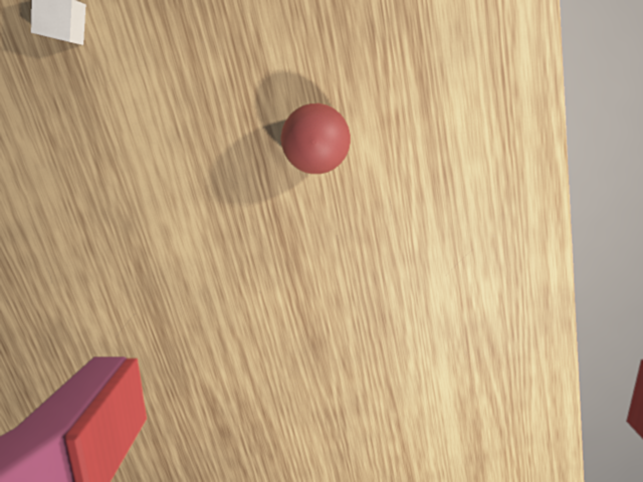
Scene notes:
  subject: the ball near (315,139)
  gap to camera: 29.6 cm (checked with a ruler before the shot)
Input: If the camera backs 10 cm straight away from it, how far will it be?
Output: 39.6 cm.
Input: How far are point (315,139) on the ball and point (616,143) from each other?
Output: 110.1 cm.
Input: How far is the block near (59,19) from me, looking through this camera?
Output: 30.8 cm.
